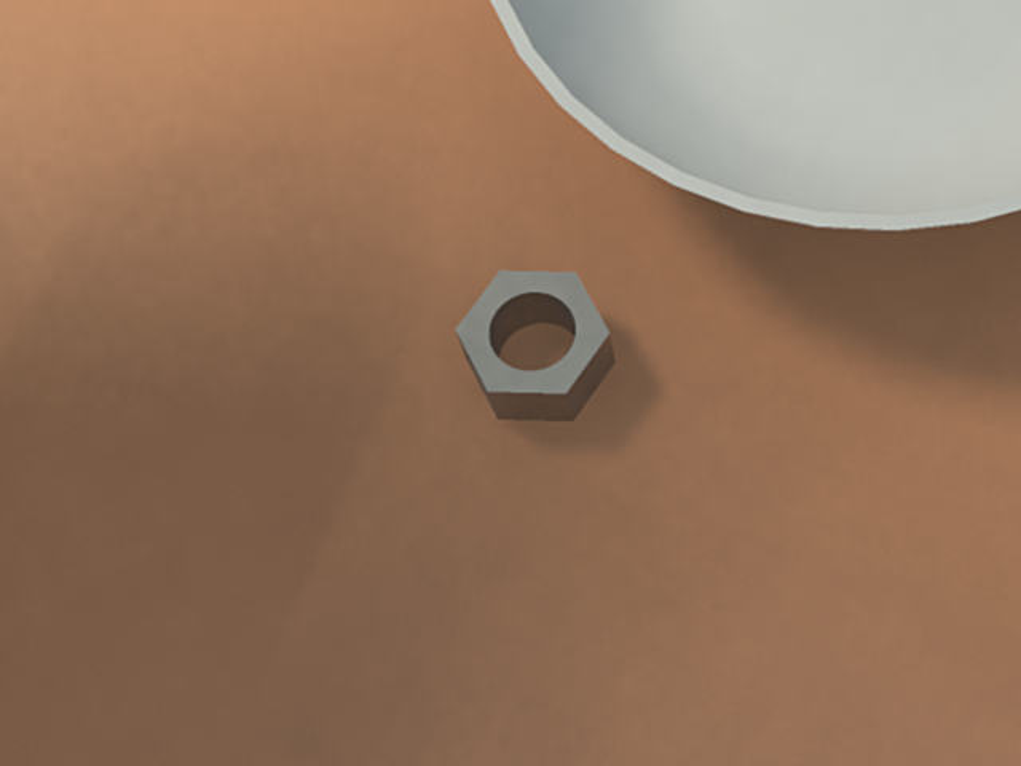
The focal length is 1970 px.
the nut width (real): 2.6 centimeters.
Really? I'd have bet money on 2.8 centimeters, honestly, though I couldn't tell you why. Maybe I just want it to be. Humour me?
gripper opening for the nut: 2.6 centimeters.
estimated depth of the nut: 38.4 centimeters.
